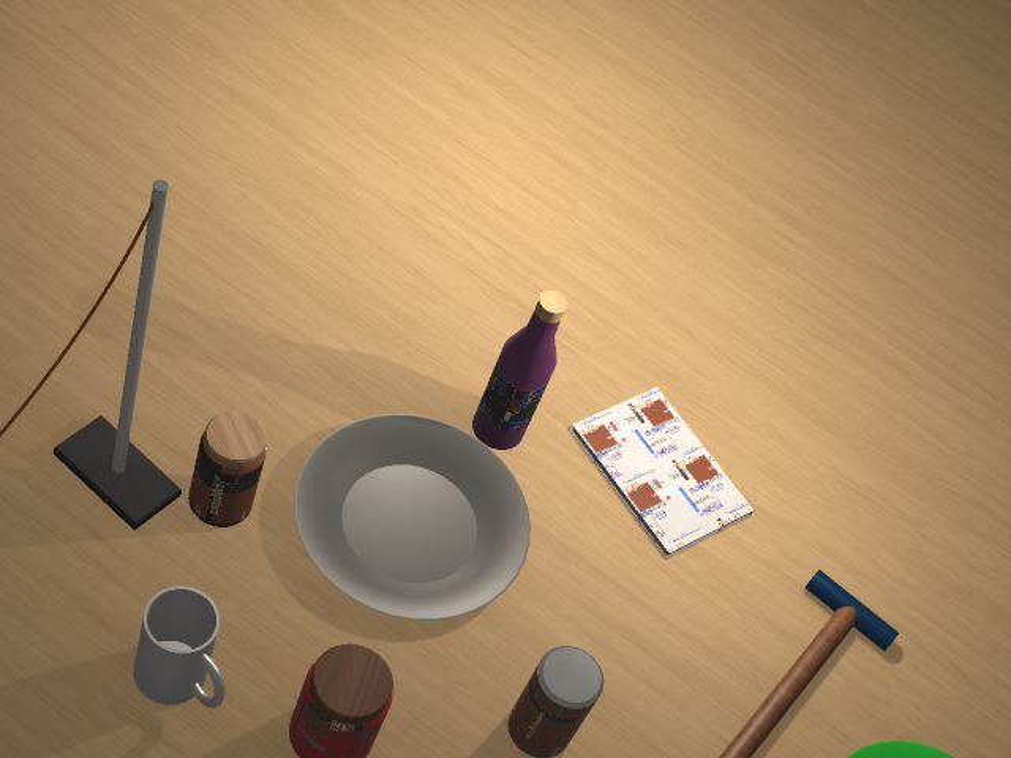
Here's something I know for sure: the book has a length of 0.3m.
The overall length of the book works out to 0.3m.
